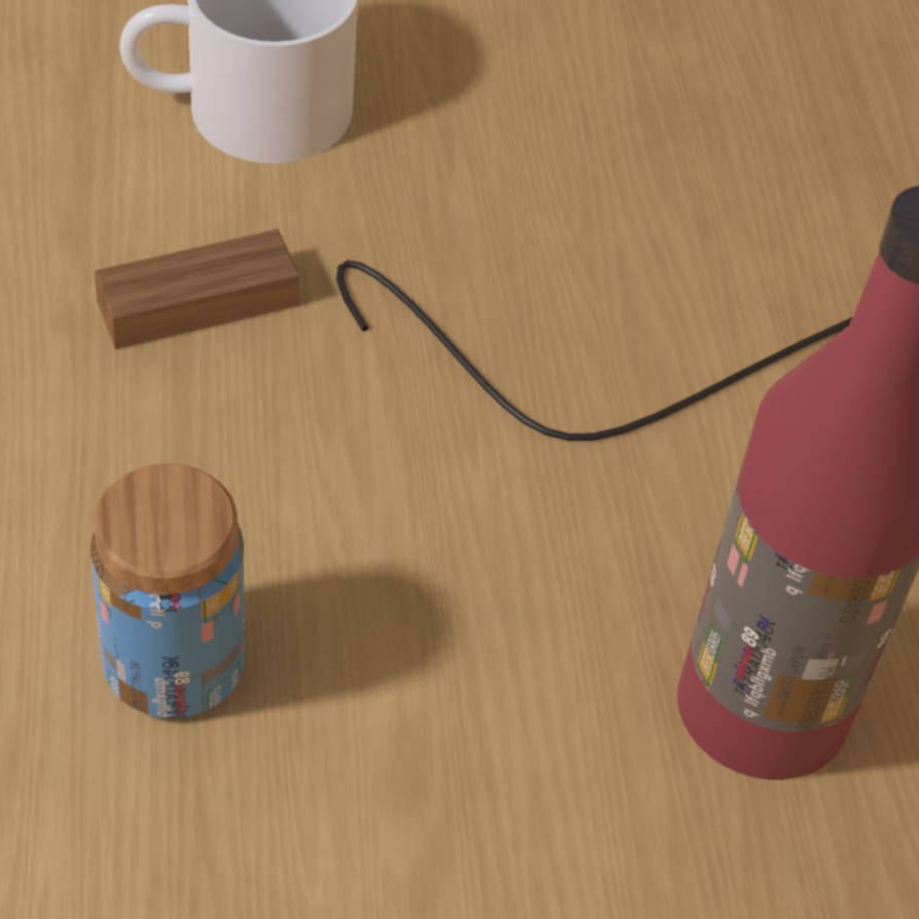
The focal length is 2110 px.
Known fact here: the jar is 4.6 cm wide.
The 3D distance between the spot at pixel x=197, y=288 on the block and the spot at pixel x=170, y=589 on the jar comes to 18.6 cm.
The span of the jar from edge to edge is 4.6 cm.
